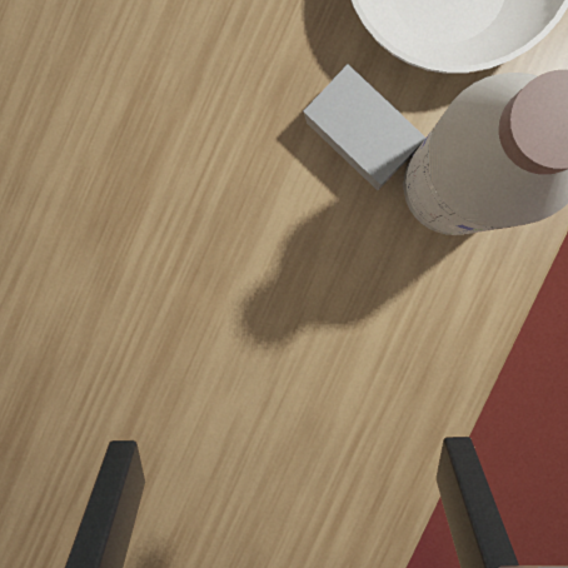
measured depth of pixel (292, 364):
33.4 centimetres
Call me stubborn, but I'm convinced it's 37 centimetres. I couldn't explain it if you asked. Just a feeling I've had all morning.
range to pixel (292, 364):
33.4 centimetres
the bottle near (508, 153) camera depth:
17.2 centimetres
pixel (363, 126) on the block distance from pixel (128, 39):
16.3 centimetres
